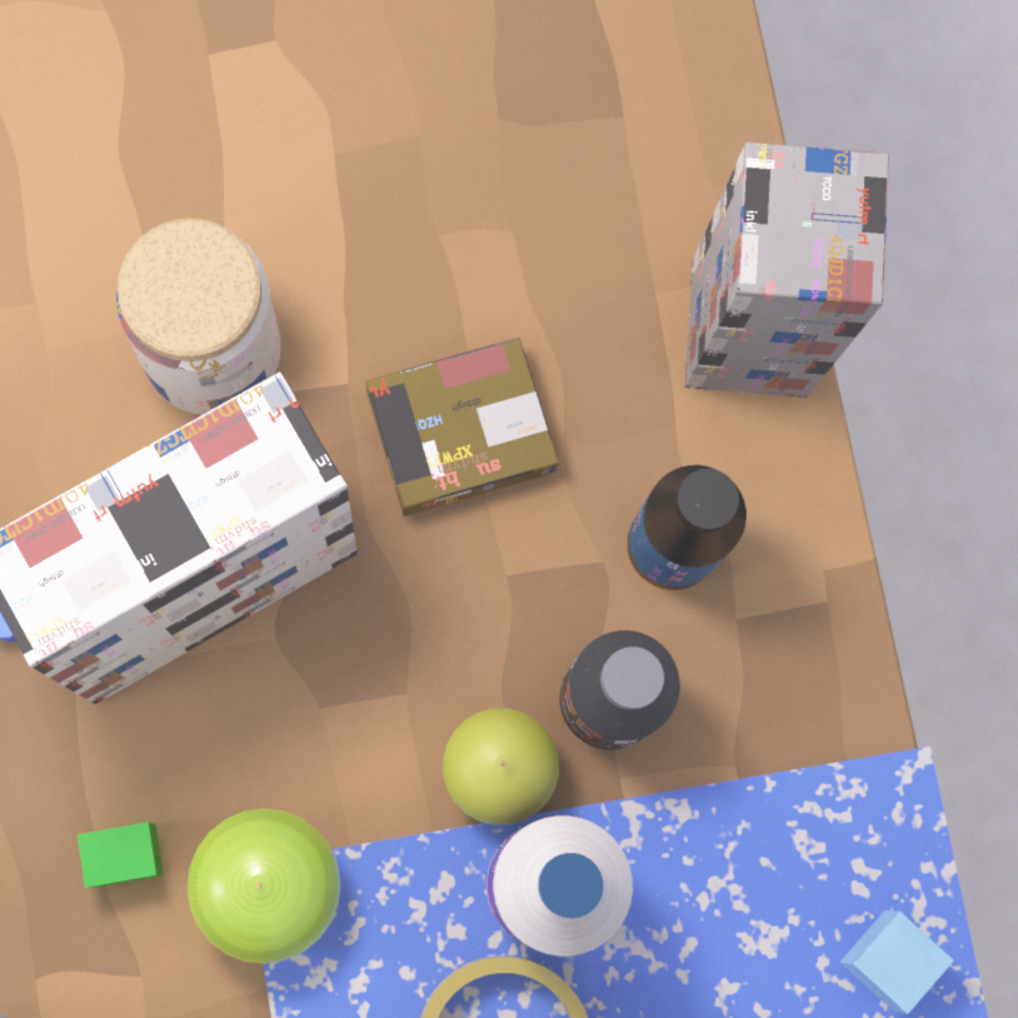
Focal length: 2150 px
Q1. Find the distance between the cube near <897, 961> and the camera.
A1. About 111 cm.

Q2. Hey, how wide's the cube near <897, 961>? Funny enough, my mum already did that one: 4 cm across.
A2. 4 cm.

